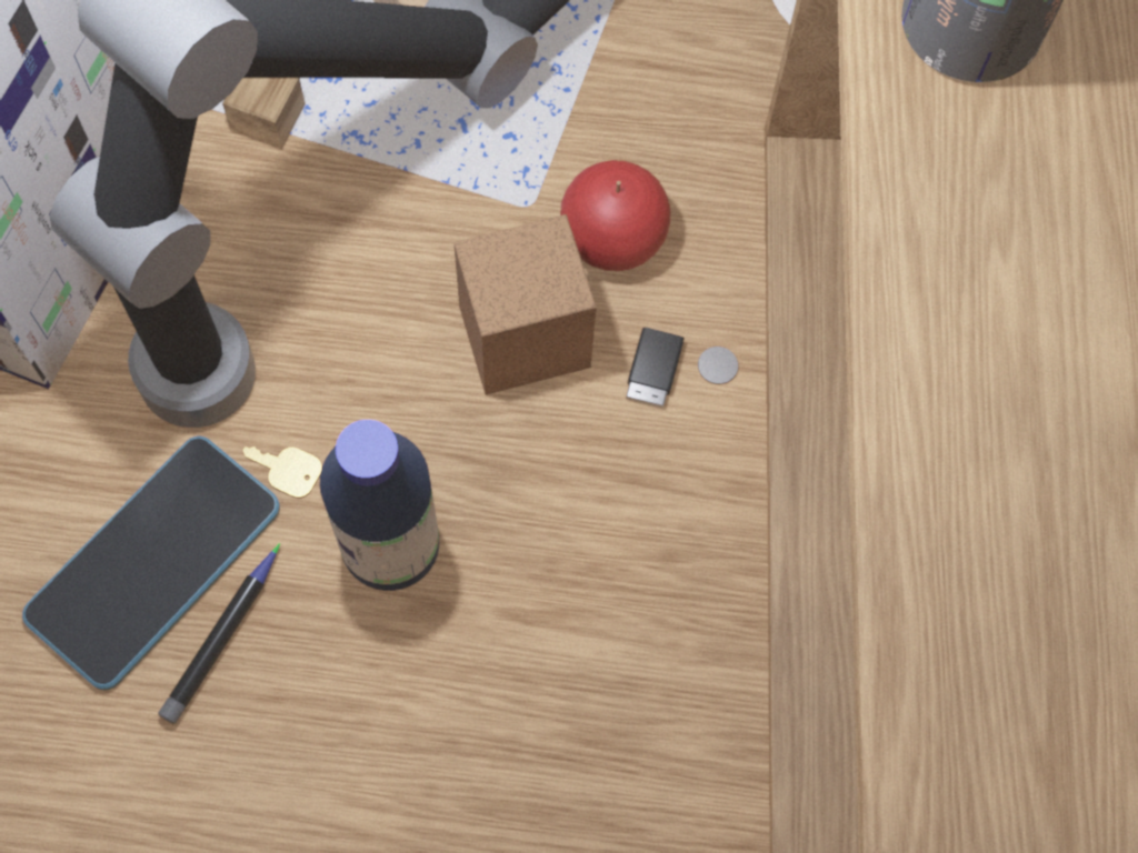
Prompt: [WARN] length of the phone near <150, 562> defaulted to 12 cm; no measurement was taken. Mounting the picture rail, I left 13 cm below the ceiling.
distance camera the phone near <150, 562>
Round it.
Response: It's about 99 cm away.

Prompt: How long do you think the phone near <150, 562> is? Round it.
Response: Around 14 cm, longest side.

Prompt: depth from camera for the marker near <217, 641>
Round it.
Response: It's about 97 cm away.

